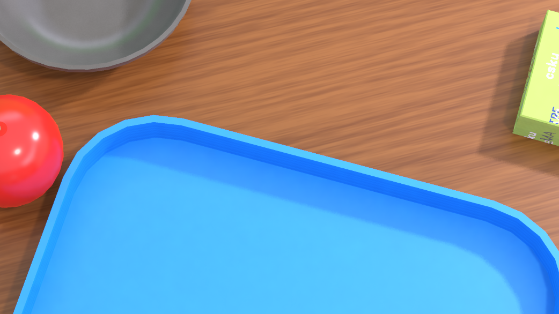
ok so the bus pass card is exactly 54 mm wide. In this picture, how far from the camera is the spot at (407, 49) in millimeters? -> 932
